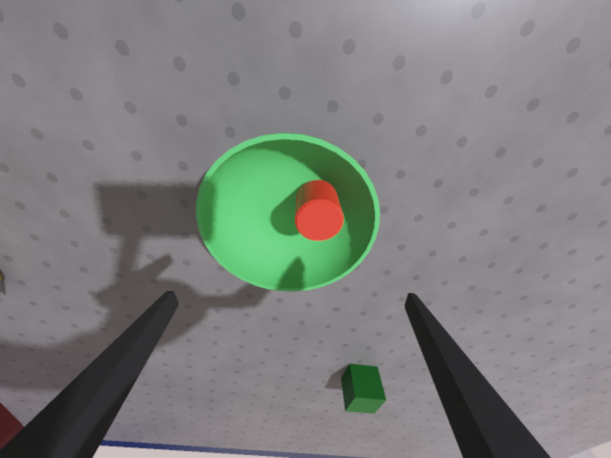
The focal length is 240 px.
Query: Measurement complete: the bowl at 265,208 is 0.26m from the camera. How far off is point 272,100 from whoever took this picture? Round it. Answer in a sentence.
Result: The distance from the camera to point 272,100 is 0.21m.
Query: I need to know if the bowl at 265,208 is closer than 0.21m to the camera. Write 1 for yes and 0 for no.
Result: 0
